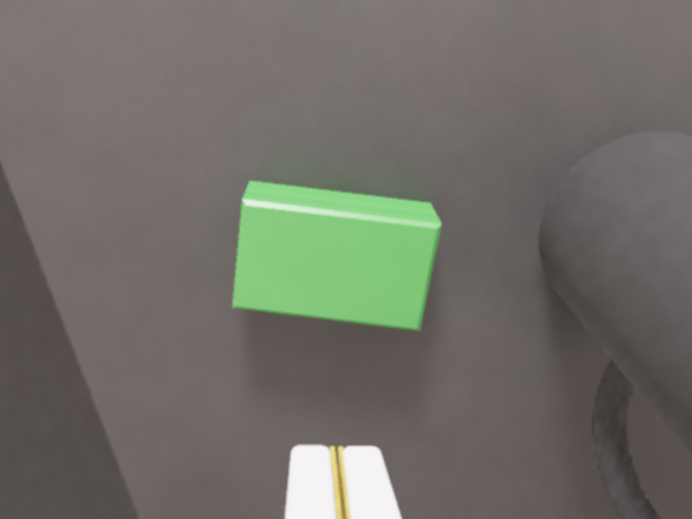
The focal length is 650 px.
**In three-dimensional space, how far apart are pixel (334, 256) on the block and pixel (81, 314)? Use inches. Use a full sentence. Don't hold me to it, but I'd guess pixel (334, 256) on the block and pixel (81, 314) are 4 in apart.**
From pixel (334, 256) on the block to pixel (81, 314) it is 3.9 in.

